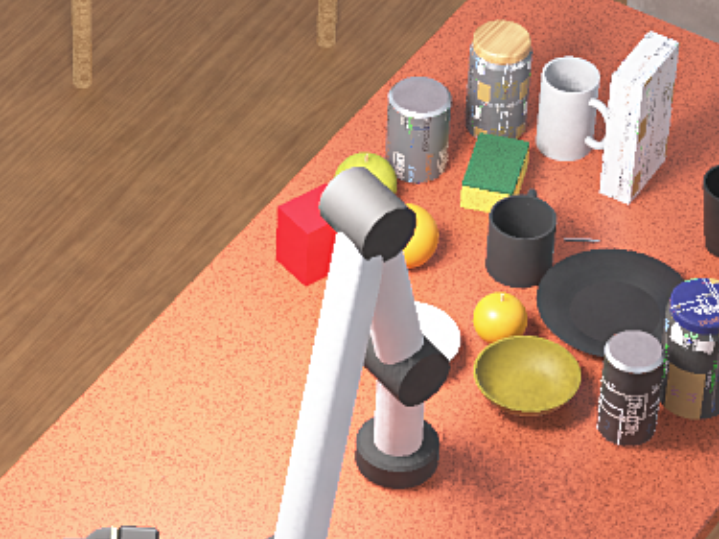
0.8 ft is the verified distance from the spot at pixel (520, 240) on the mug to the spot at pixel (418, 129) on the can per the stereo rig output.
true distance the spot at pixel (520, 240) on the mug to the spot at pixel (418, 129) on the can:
0.8 ft
